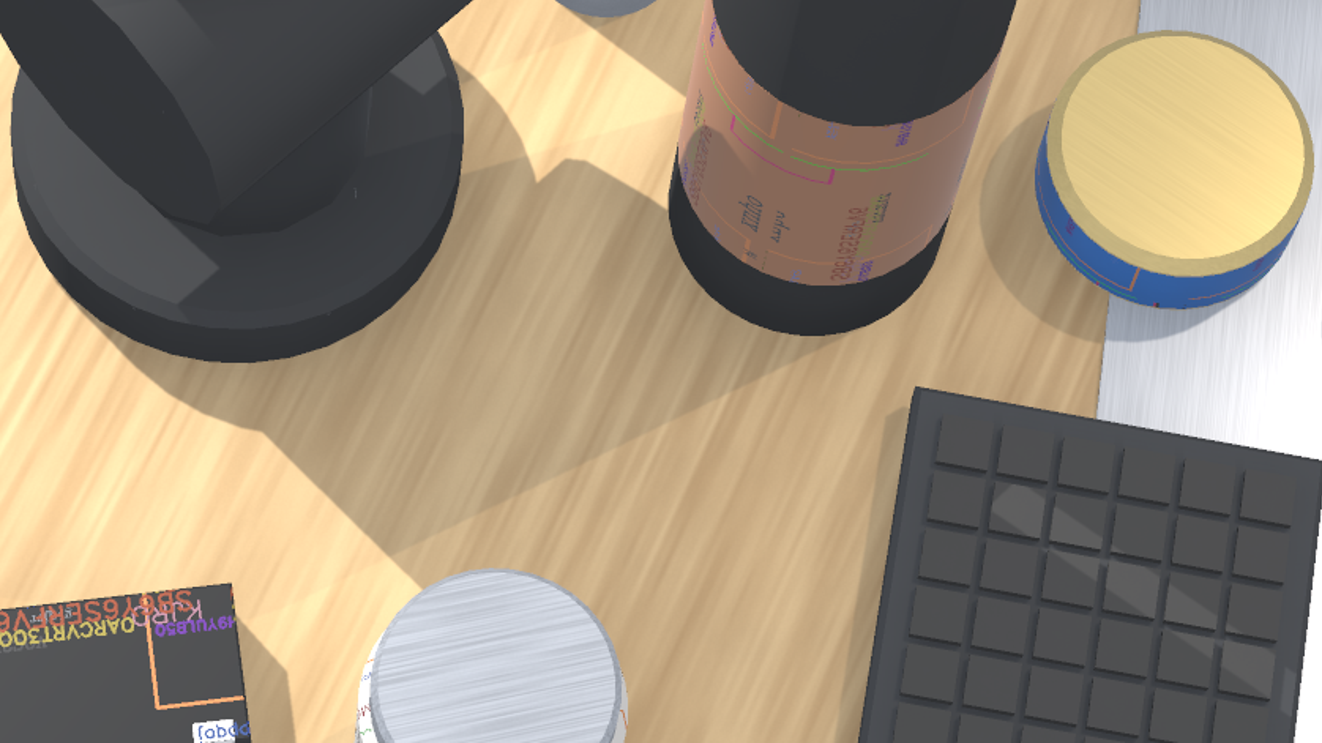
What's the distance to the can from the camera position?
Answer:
1.65 m
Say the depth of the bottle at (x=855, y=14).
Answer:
1.46 m
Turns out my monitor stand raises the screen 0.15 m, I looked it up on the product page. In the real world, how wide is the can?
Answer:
0.08 m
